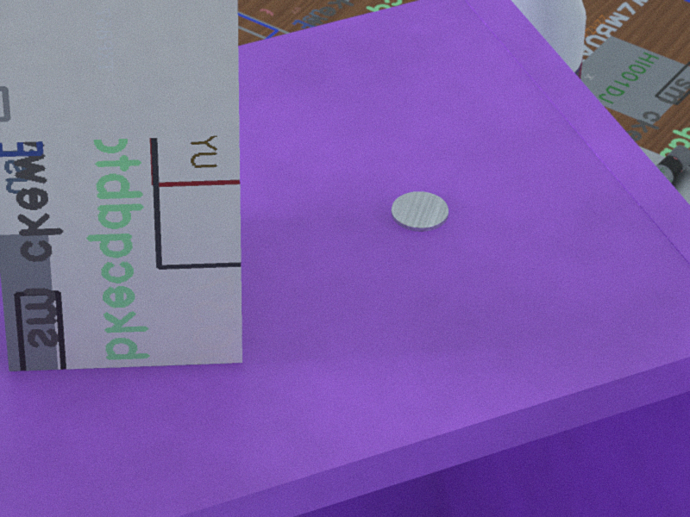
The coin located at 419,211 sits 0.897 meters from the camera.
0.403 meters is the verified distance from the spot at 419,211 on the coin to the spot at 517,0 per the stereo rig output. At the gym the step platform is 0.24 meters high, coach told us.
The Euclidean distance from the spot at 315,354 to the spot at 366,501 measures 0.312 meters.
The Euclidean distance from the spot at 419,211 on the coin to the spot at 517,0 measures 0.403 meters.
